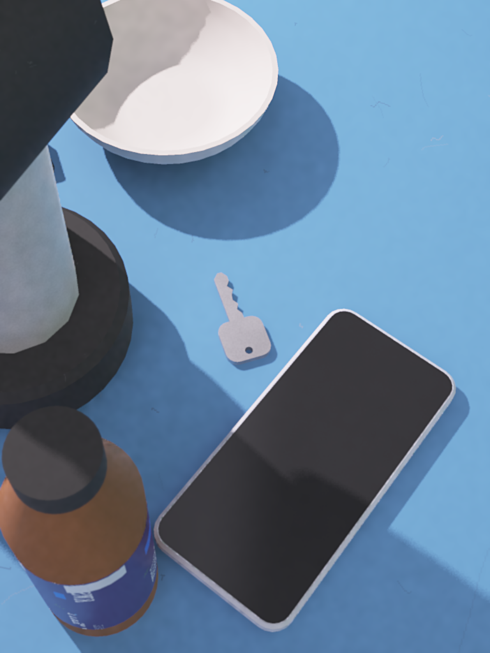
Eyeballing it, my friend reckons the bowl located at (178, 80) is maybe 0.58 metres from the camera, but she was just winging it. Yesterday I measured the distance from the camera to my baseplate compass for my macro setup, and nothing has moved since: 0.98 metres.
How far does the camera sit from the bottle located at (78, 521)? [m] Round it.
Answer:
0.29 metres
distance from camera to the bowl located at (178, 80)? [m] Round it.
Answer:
0.55 metres
